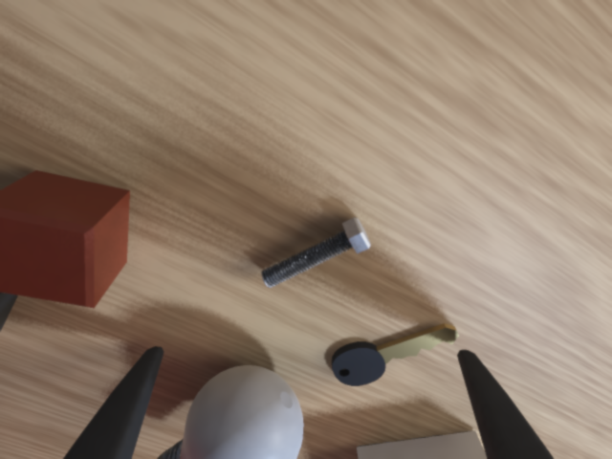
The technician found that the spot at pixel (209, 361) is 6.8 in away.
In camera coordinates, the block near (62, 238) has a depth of 4.2 in.
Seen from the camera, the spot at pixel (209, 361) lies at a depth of 6.8 in.
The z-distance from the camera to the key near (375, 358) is 6.6 in.
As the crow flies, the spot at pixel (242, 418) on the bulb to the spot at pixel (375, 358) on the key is 2.5 in.
